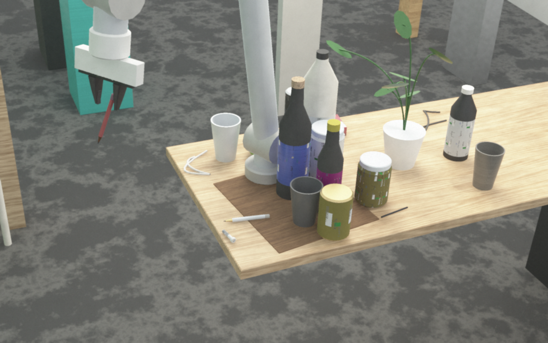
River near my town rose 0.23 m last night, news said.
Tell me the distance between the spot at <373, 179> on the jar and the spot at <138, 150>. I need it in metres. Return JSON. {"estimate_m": 2.07}
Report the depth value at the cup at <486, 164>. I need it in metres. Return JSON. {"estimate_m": 1.85}
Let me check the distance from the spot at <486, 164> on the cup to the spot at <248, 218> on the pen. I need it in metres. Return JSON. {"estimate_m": 0.6}
